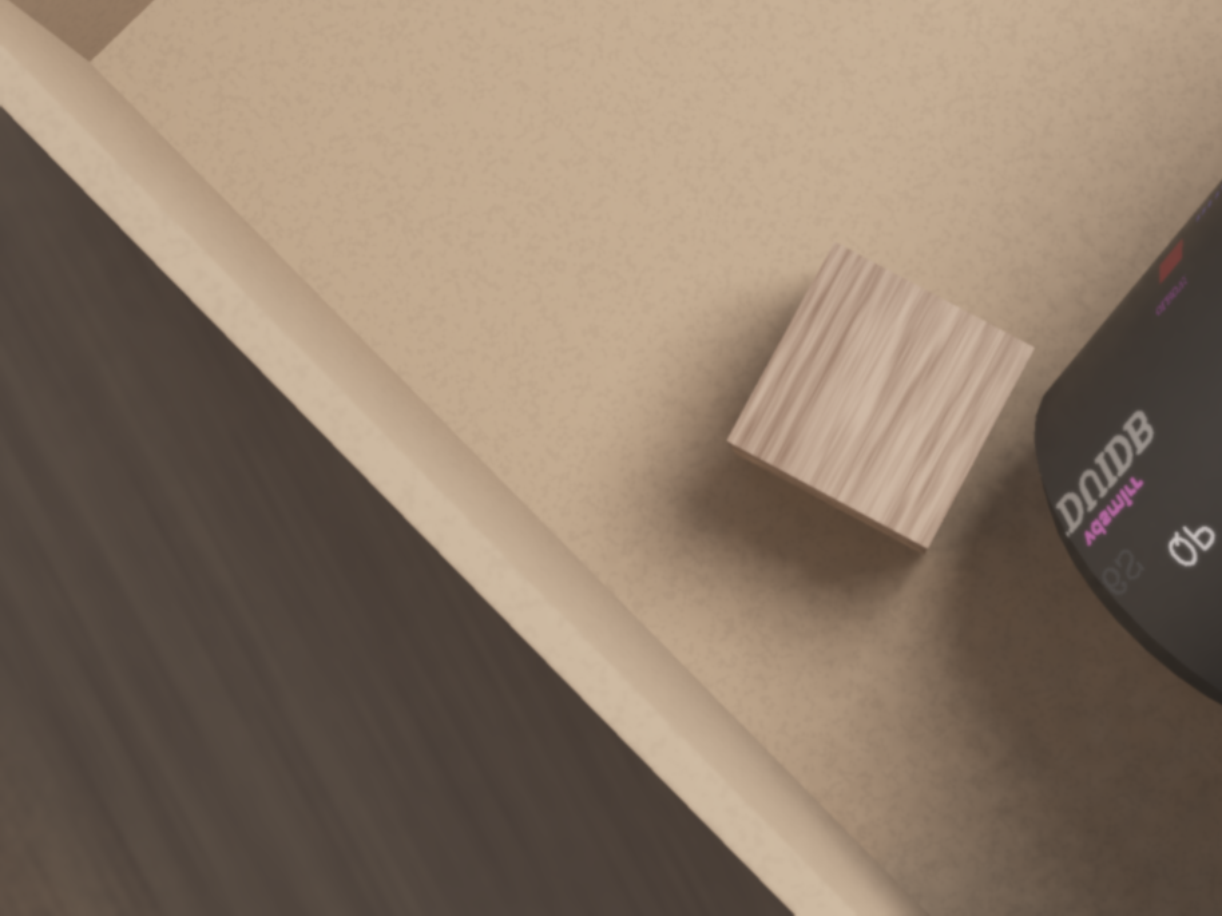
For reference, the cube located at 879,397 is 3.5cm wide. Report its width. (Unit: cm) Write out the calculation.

Actual size ≈ 3.5 cm (from the question)
There's nothing to calculate: the width is 3.5 cm.
